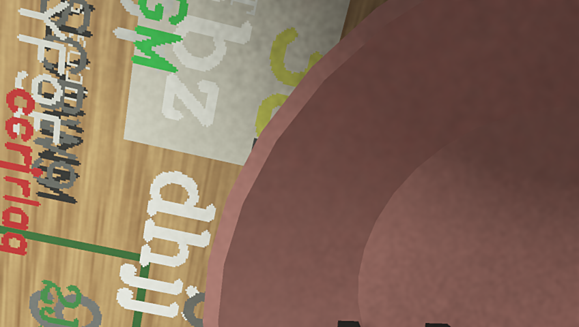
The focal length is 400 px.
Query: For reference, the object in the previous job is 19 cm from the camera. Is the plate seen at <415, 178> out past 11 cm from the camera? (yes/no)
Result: no
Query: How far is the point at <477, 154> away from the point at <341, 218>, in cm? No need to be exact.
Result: approximately 3 cm
